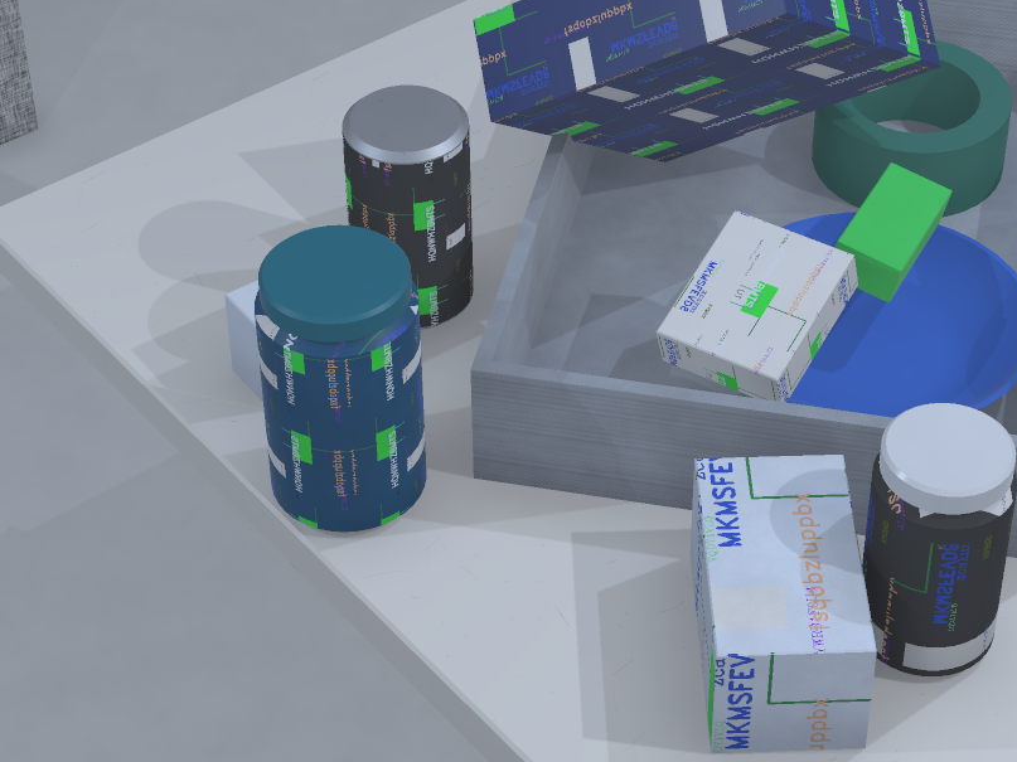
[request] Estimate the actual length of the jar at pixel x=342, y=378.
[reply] close to 0.15 m
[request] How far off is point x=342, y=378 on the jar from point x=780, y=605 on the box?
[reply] My estimate is 0.23 m.
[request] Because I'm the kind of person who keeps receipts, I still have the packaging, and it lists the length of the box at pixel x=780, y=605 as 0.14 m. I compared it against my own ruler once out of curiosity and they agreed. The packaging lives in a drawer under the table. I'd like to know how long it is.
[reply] It's 0.14 m, as stated.
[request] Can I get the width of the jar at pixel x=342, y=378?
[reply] 0.08 m wide.
